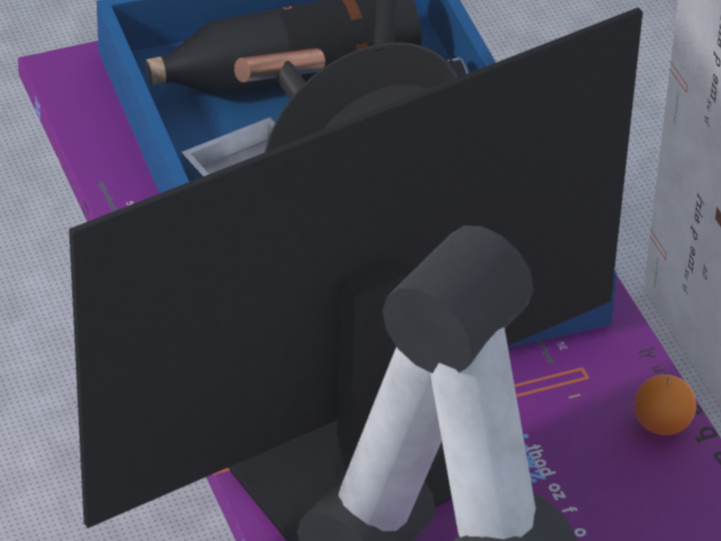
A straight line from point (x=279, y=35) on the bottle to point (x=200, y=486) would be 2.4 feet long.
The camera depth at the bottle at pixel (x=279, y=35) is 11.6 feet.
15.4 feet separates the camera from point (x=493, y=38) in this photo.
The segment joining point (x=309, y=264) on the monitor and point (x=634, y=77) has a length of 1.2 feet.
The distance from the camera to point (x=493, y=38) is 15.4 feet.
